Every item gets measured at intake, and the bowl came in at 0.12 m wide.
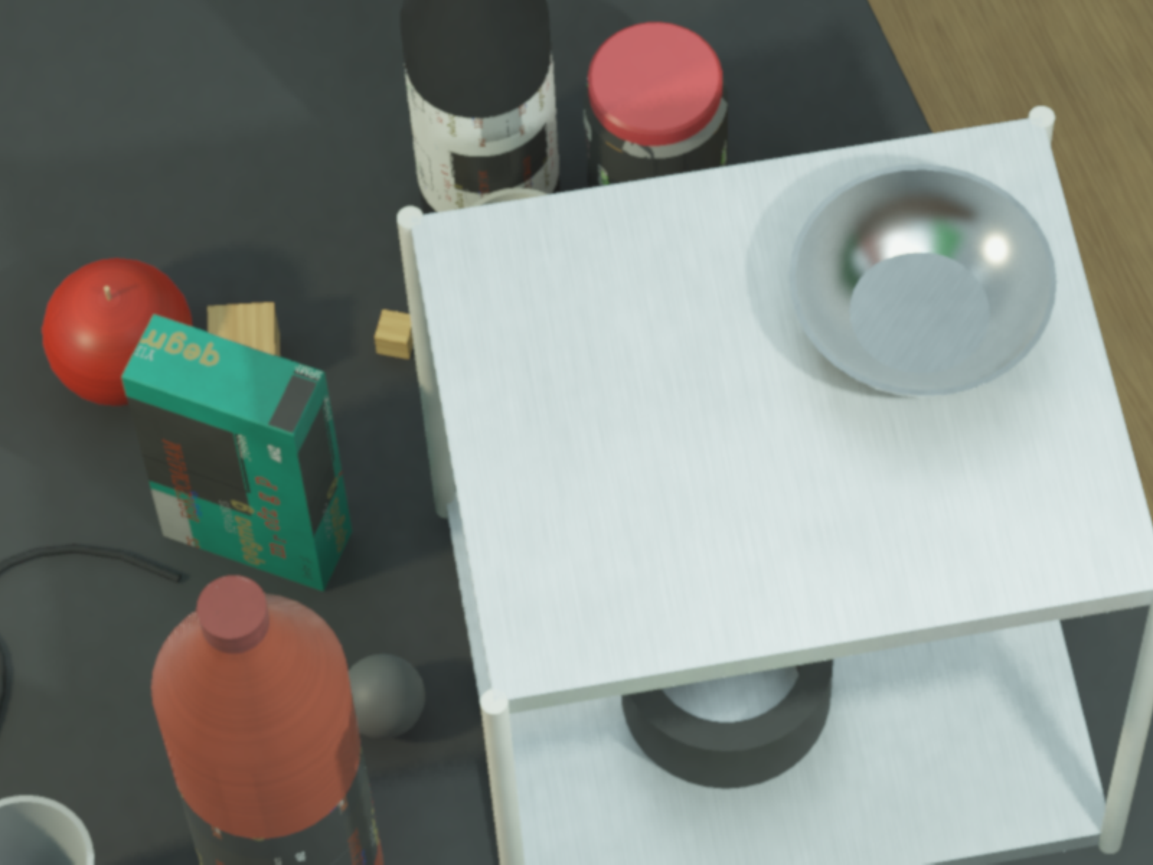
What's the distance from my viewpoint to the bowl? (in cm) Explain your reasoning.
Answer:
True span = 12.0 cm (as stated)
Edges: (790, 281), (1055, 281)
Span in pixels = 1055 − 790 = 265 px
Focal length ≈ 4020 px
Distance from the camera = focal length × true span / span in pixels = 4020 × 12.0 / 265 = 182.0 cm
